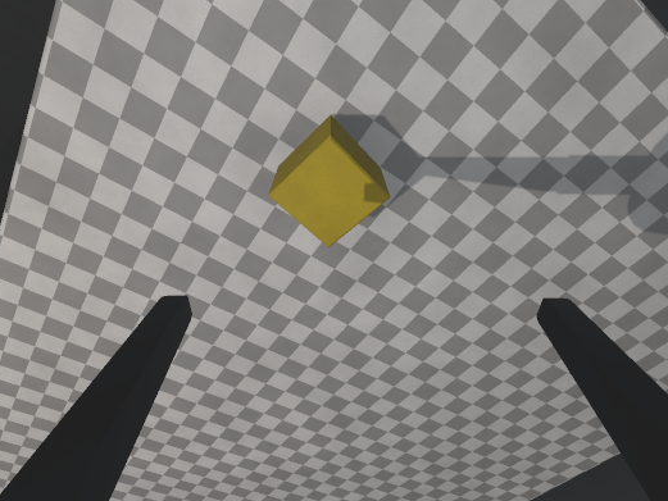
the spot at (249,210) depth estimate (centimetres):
24.3
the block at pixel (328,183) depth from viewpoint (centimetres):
18.4
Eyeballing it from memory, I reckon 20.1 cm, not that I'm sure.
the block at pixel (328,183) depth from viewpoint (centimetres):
18.4
